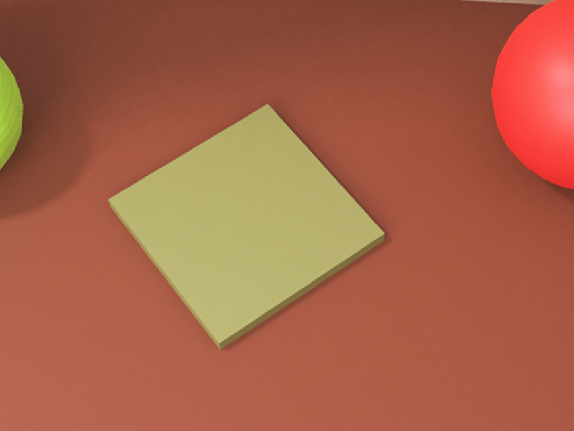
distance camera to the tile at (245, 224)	17.4 inches.
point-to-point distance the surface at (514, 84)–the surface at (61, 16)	8.2 inches.
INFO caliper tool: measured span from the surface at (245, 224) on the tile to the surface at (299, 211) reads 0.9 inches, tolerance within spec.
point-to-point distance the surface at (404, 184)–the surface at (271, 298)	3.1 inches.
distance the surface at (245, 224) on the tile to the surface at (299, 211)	0.9 inches.
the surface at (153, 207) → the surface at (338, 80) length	4.1 inches.
